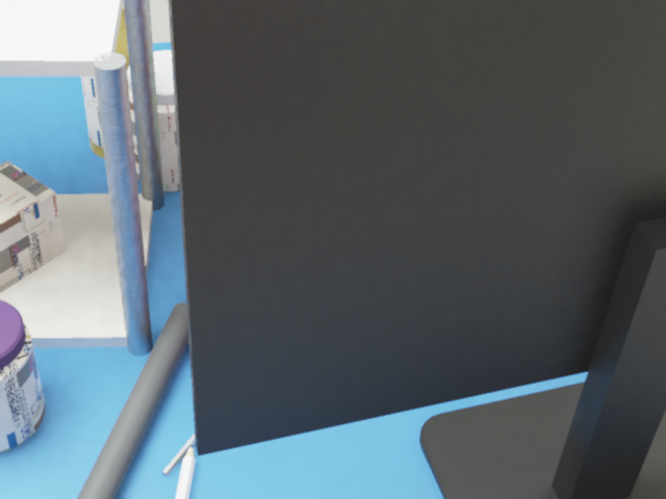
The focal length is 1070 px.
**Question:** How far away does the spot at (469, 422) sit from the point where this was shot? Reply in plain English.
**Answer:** It's roughly 86.8 centimeters from the lens.

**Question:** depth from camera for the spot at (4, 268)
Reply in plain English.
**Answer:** Its depth is about 93.4 centimeters.

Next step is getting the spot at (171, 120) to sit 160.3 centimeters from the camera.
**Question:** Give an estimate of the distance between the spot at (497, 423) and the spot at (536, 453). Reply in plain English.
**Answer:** I'd say 4 centimeters.

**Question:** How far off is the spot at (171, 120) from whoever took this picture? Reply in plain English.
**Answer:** Roughly 101.3 centimeters from the viewpoint.

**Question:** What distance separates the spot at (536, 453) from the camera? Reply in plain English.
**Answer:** 84.8 centimeters from the camera.

